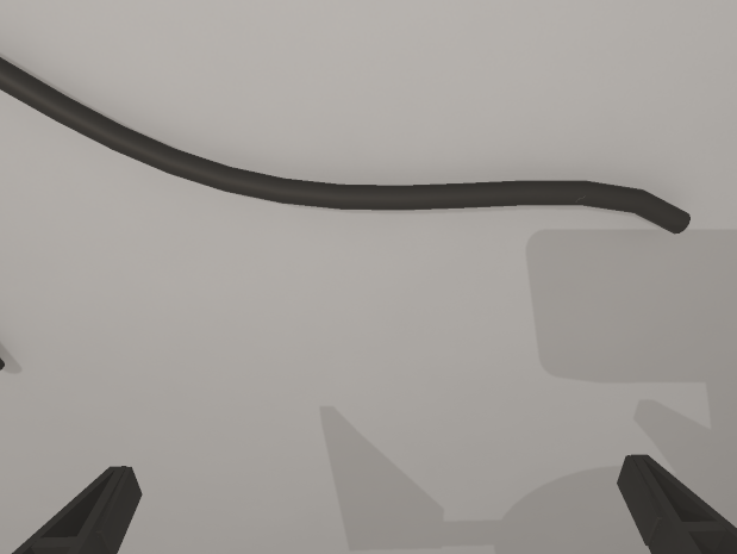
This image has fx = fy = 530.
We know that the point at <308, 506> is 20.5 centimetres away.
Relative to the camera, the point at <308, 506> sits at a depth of 20.5 centimetres.
